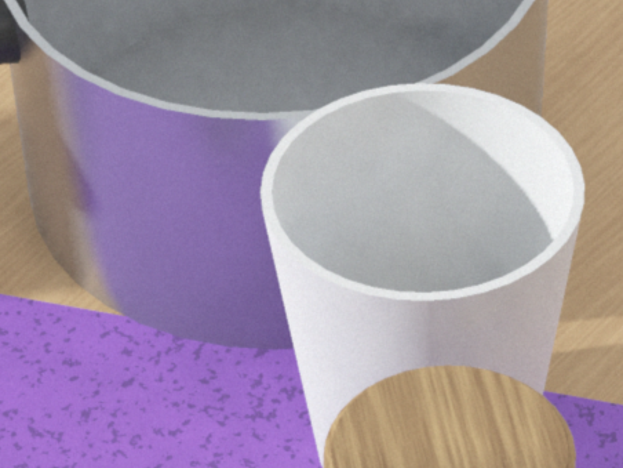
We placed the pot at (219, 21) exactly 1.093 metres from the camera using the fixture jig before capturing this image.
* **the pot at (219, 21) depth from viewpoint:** 1.093 metres
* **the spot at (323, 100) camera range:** 1.063 metres
